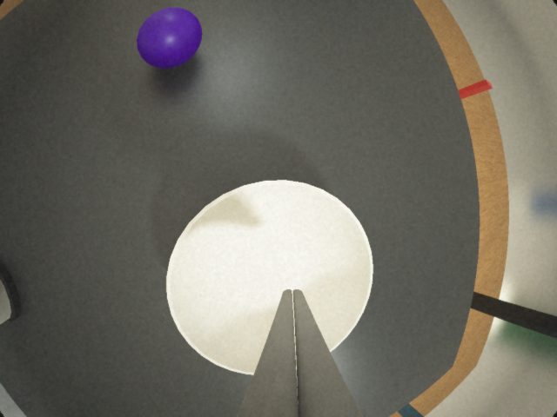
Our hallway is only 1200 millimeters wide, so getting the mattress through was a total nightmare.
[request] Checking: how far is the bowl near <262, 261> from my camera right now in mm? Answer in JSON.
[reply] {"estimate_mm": 204}
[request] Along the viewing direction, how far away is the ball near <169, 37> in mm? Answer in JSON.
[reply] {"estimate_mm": 124}
